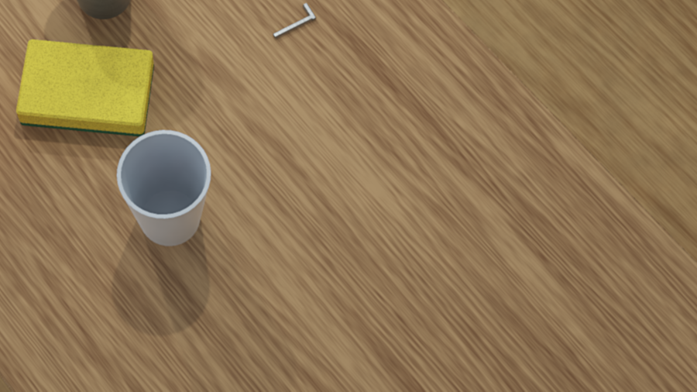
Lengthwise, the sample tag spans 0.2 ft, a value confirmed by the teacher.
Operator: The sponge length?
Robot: About 0.4 ft
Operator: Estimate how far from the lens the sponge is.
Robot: About 4.5 ft
